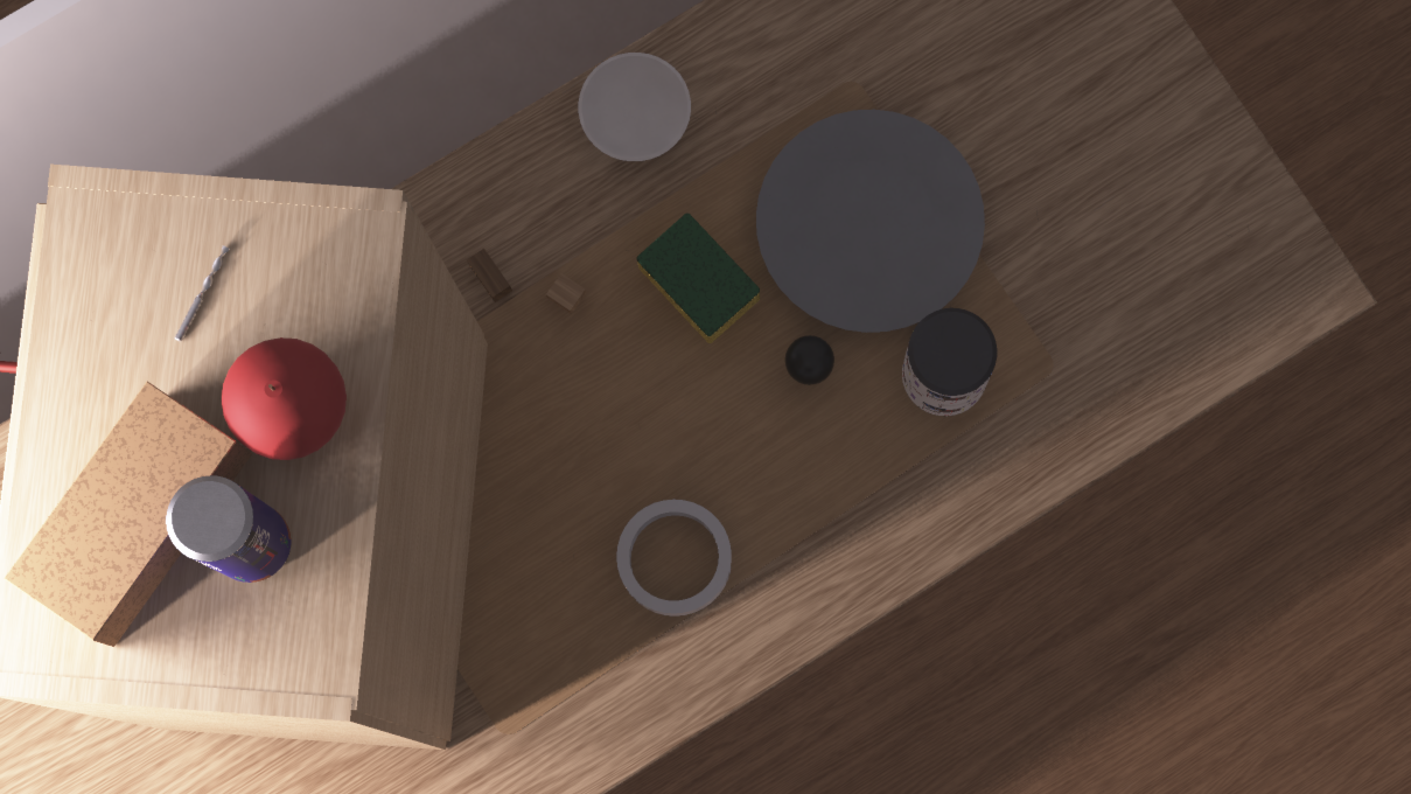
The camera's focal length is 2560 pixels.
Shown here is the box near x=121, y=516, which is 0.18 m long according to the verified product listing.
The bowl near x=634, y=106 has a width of 0.11 m.
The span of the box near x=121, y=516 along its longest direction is 0.18 m.
